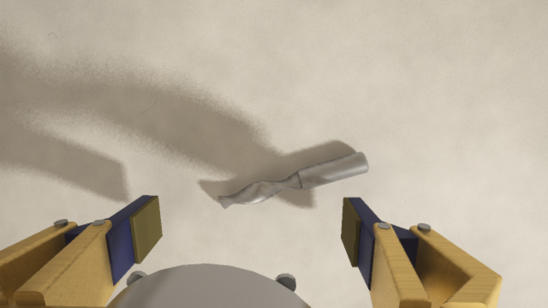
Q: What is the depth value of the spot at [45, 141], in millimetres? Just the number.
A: 160
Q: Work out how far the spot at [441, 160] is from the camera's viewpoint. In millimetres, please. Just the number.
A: 151
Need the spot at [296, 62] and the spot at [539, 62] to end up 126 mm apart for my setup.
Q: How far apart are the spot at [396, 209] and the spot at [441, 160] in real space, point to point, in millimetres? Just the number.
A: 36
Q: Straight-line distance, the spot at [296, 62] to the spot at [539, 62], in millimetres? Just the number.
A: 121
